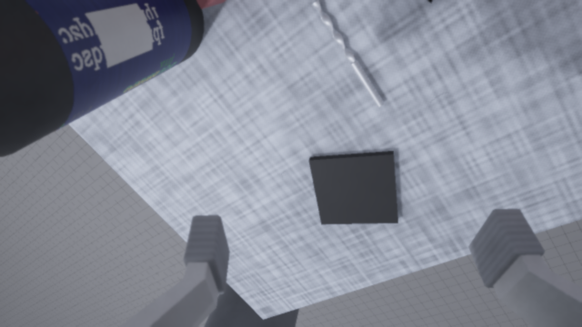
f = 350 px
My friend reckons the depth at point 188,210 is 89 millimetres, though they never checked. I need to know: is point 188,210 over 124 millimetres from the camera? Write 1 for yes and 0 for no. 1
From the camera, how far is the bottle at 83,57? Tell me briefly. Estimated at 105 millimetres.
